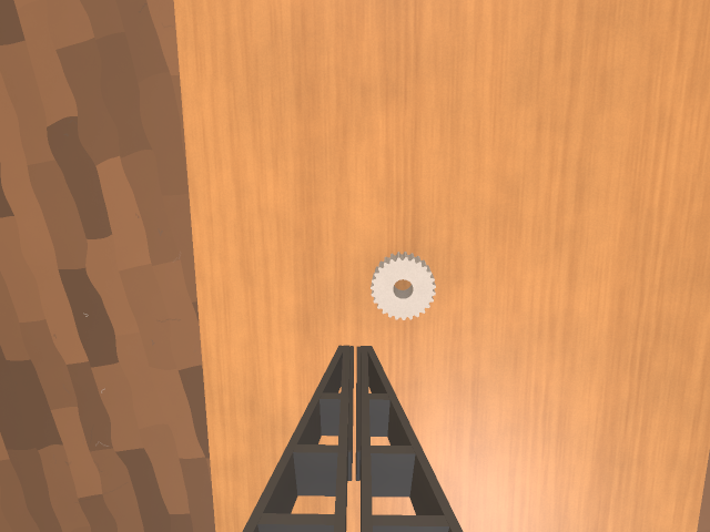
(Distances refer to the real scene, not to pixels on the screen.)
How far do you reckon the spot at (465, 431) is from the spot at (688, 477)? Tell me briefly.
roughly 120 mm

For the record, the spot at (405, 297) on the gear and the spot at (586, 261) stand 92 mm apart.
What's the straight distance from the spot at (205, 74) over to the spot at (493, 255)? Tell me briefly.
Straight line: 169 mm.

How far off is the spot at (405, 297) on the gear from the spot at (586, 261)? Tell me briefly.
Straight line: 92 mm.

